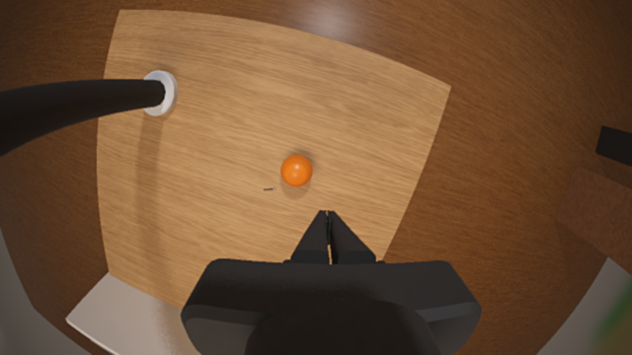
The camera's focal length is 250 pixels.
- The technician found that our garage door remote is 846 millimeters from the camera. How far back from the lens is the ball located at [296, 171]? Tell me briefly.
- 413 millimeters.
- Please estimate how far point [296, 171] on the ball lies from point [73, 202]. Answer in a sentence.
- I'd say 2290 millimeters.
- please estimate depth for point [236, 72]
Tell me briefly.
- Estimated at 415 millimeters.
